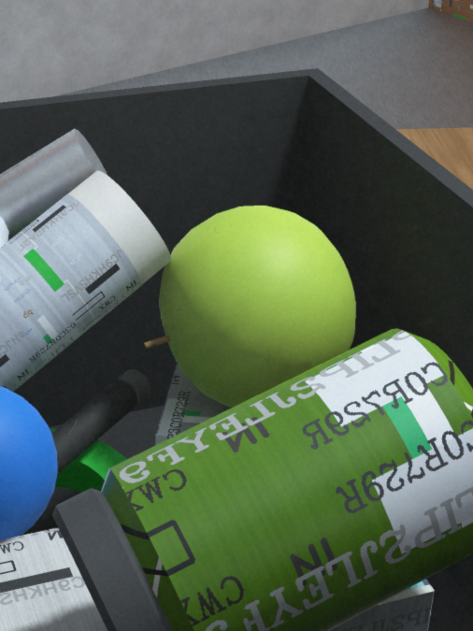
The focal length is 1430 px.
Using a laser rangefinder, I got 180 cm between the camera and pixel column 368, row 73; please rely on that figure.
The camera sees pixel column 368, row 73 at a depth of 180 cm.
